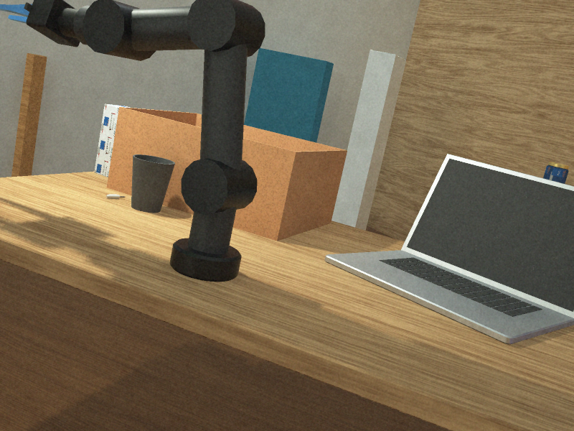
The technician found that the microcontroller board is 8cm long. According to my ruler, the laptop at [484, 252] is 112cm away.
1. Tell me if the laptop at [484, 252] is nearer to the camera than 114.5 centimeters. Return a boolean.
True
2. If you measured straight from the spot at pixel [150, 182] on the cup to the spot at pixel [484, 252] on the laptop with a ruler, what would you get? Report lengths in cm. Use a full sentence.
The vector from the spot at pixel [150, 182] on the cup to the spot at pixel [484, 252] on the laptop has a length of 58.8 centimeters.
